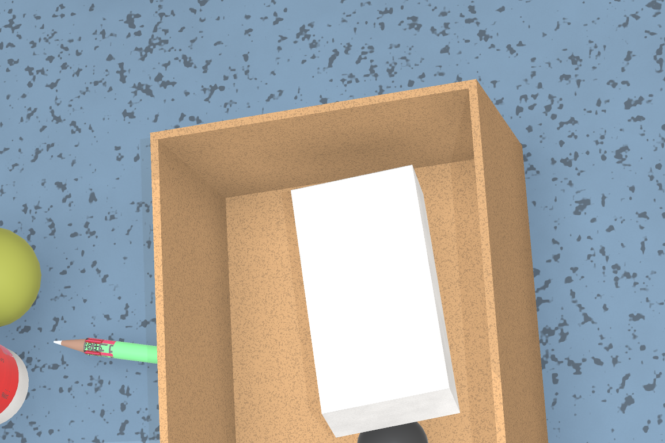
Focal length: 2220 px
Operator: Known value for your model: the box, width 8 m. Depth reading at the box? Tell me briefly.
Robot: It's roughly 129 cm from the lens.
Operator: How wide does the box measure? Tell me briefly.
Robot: It looks closer to 8 cm, so I'd double-check that 8 m.
